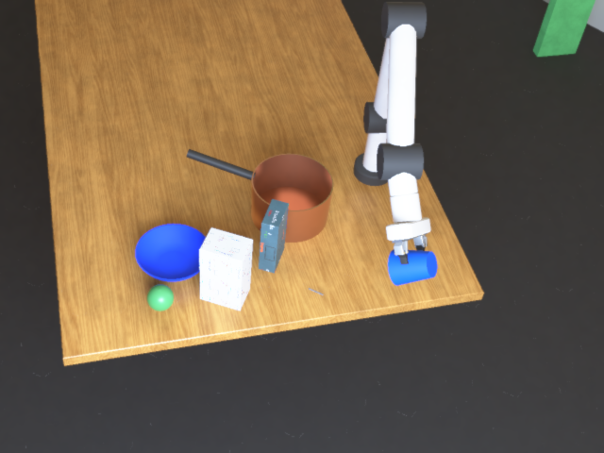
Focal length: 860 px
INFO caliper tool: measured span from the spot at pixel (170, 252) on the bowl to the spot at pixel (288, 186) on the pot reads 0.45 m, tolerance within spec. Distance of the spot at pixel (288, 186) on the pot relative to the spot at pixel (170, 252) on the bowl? 0.45 m
